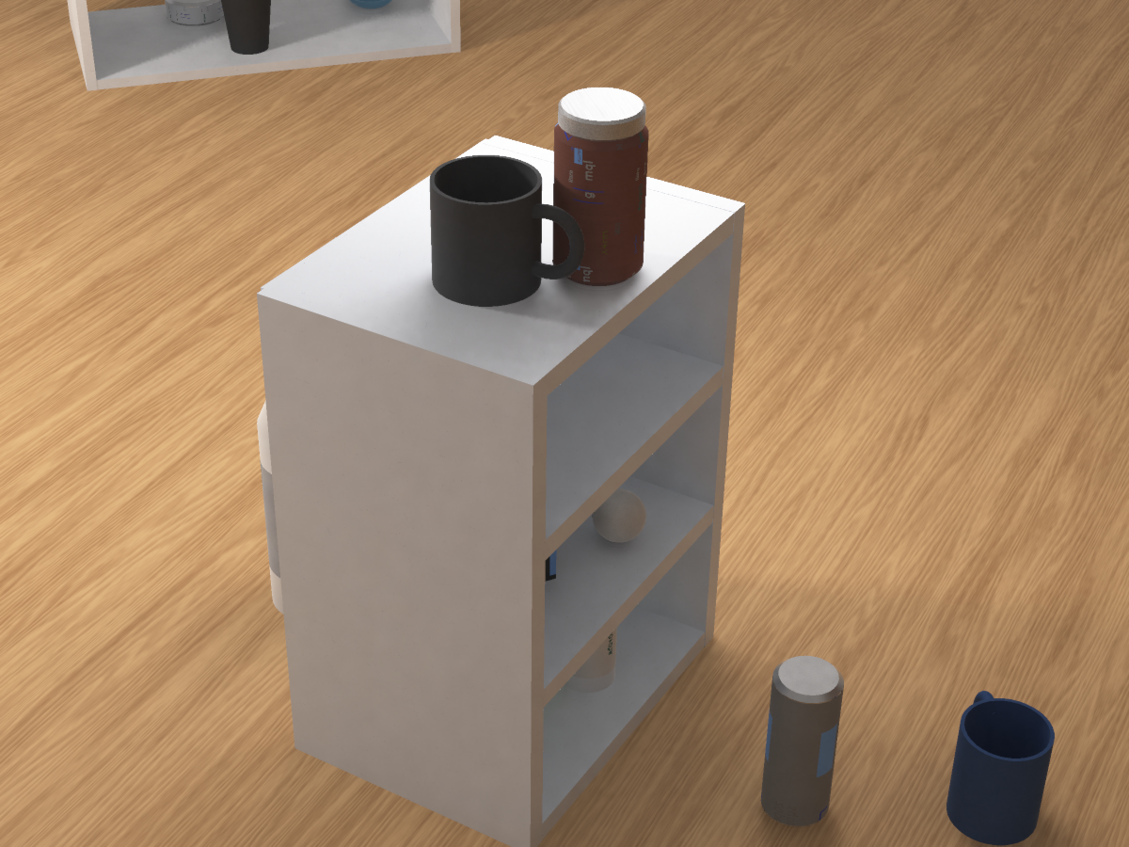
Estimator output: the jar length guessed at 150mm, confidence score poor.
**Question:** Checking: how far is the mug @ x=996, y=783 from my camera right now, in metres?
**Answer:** Around 1.44 m

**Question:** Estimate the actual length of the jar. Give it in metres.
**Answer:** Around 0.13 m

